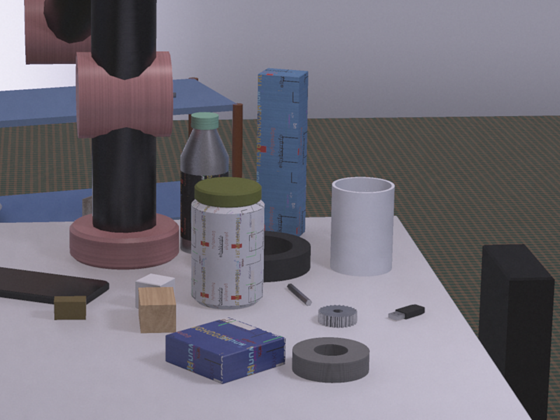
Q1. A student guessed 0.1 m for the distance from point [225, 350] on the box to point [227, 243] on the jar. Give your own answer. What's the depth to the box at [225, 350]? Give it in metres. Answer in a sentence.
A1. That's 1.74 m.

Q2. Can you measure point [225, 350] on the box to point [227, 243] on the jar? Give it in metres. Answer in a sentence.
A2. They're about 0.2 m apart.

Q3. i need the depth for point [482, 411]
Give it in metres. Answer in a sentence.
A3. It's about 1.68 m away.

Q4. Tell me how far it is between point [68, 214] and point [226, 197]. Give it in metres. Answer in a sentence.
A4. That's roughly 1.4 m.

